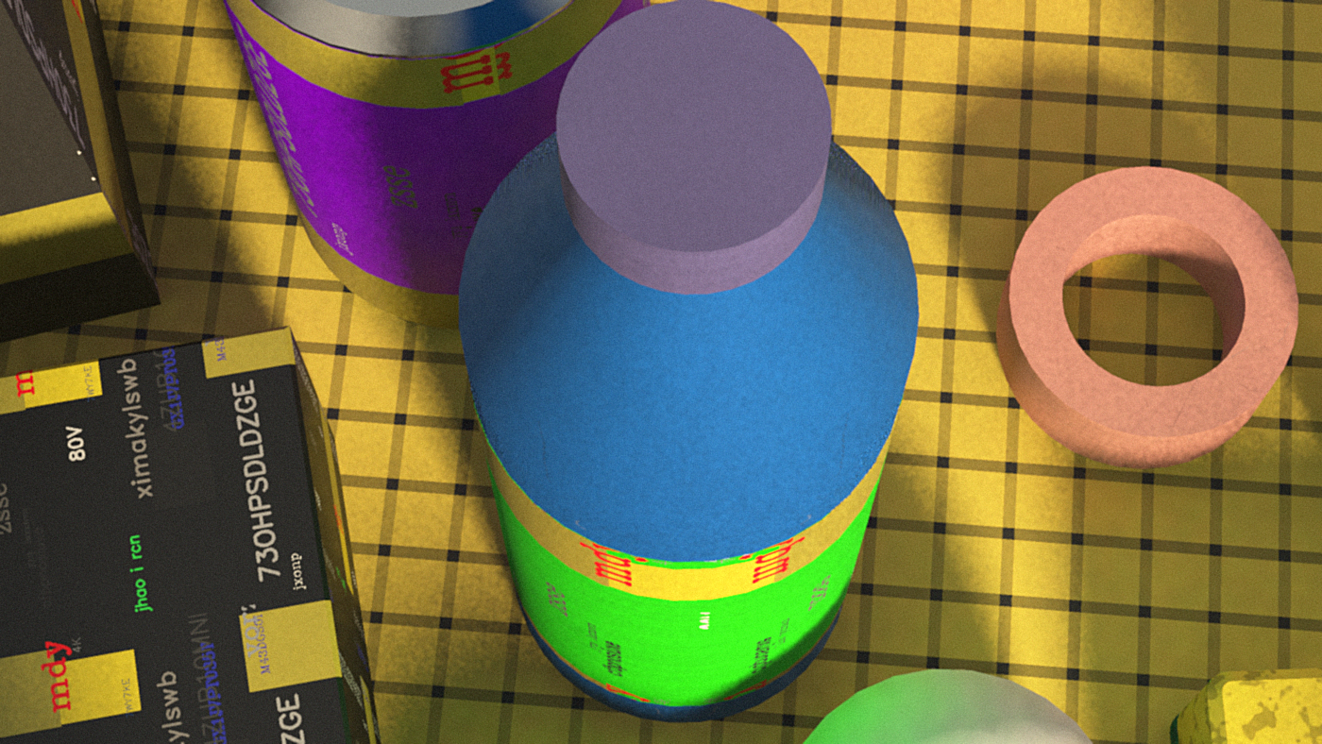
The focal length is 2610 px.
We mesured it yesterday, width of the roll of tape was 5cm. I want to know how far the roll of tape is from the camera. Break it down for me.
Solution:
Physical size = 5.0 cm (from the question)
Edges: (1024, 236), (1263, 396)
Size in pixels = √((1263 - 1024)² + (396 - 236)²) = 288 px
Depth = focal length · physical size / size in pixels = 2610 · 5.0 / 288 = 45.3 cm
